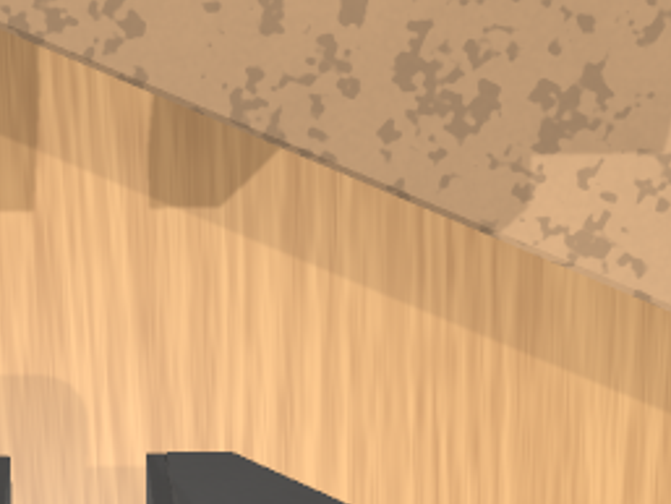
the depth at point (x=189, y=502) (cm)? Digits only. 10.4
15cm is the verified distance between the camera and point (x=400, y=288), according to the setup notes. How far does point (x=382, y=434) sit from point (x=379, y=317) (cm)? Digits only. 1.6
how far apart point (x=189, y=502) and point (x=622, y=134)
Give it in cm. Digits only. 5.5
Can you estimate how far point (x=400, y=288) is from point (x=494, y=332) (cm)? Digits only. 1.3
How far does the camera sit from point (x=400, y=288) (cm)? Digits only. 15
